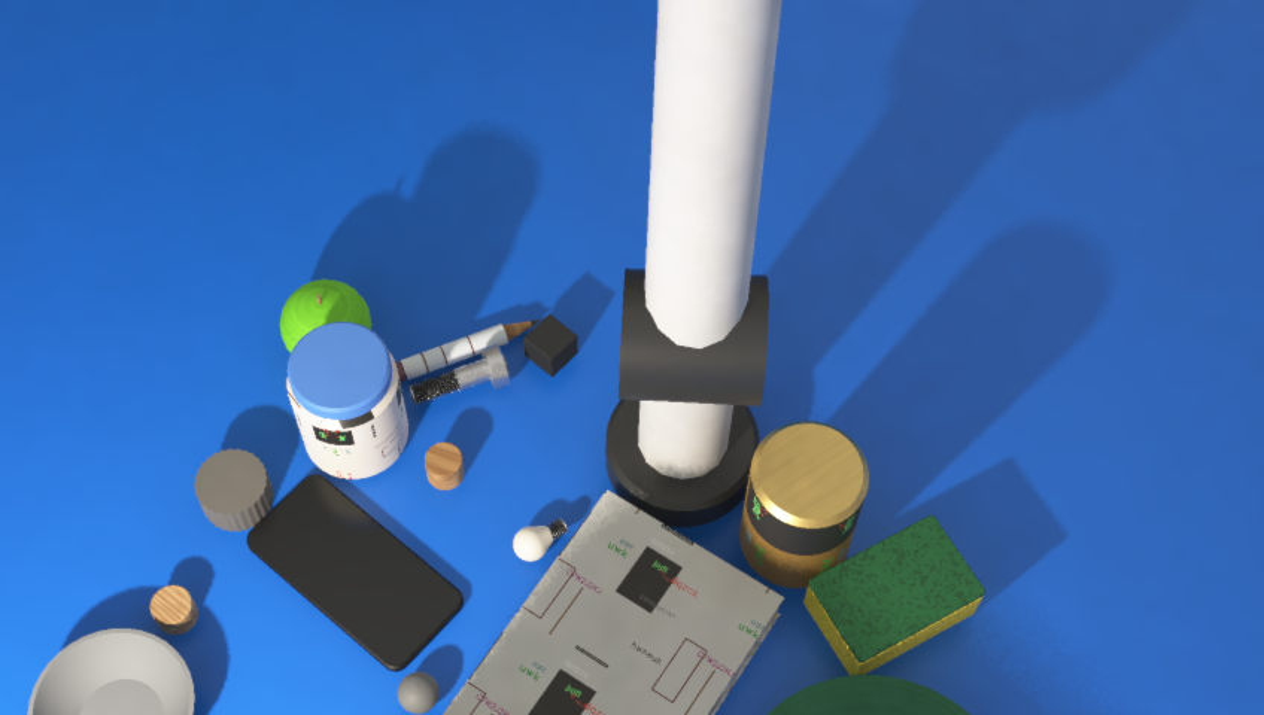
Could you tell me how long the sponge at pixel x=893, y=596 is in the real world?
My estimate is 10.3 centimeters.

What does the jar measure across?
Just about 7 centimeters.

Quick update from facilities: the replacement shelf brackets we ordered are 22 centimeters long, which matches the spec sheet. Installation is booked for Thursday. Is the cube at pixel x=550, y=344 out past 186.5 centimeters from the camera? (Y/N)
N

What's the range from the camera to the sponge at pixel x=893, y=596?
Looks like 116.5 centimeters.

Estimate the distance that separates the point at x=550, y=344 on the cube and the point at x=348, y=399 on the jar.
It's about 16.9 centimeters.

